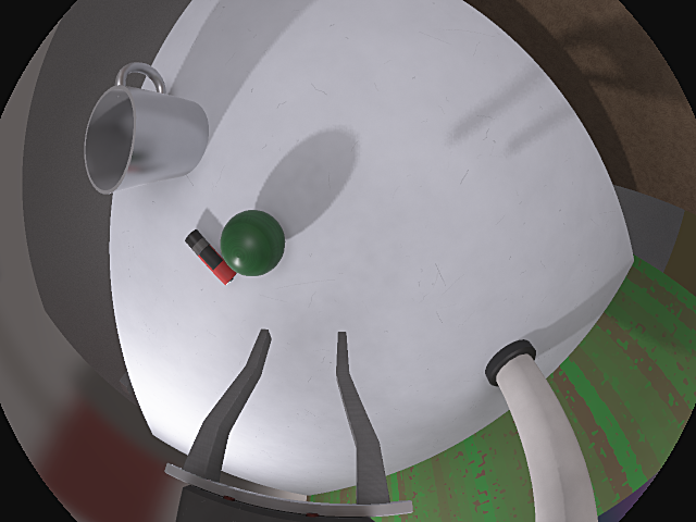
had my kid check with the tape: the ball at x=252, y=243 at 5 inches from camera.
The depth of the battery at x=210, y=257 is 6 inches.
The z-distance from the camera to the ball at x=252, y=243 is 5 inches.
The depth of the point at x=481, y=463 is 10 inches.
